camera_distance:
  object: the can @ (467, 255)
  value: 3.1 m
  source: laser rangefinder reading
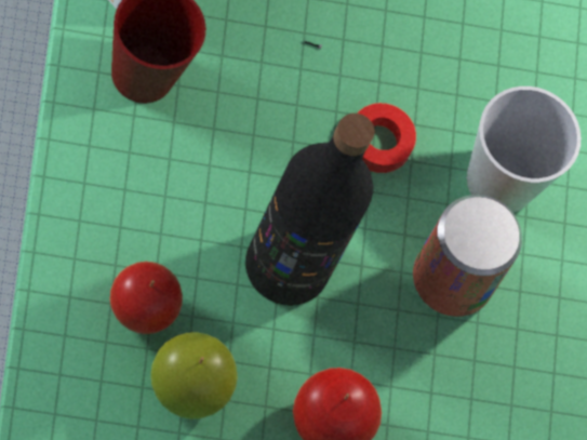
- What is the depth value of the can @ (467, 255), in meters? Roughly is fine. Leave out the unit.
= 3.1
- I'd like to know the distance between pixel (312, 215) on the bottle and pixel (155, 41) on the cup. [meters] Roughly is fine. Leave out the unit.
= 0.3
